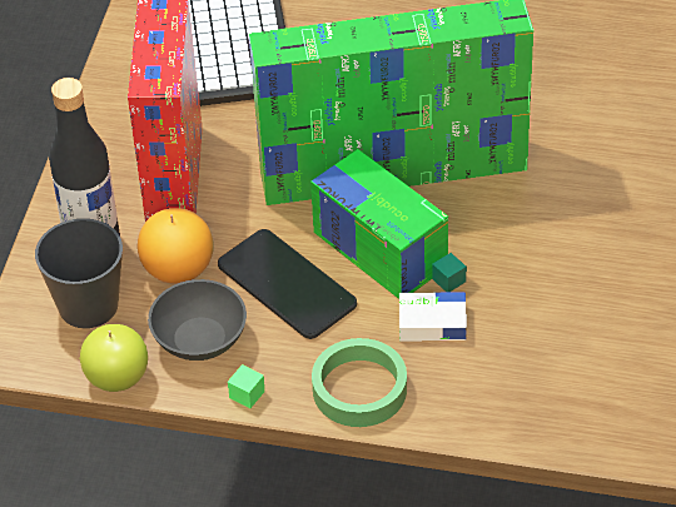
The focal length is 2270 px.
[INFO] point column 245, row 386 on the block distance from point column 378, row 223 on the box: 0.7 feet
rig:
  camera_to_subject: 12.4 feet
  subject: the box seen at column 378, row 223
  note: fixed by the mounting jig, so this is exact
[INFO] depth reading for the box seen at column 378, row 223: 12.4 feet
